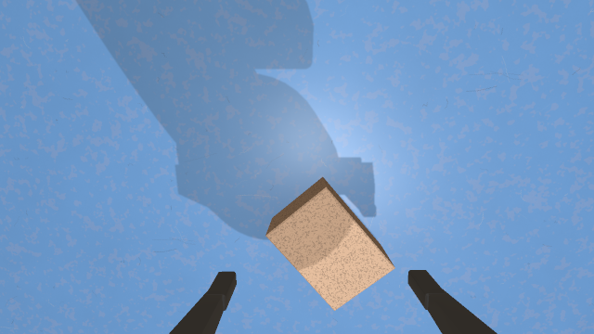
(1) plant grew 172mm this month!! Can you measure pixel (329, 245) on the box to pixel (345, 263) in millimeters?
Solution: about 15mm
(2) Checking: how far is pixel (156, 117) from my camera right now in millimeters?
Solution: about 158mm
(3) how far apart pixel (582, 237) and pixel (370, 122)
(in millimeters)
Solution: about 163mm
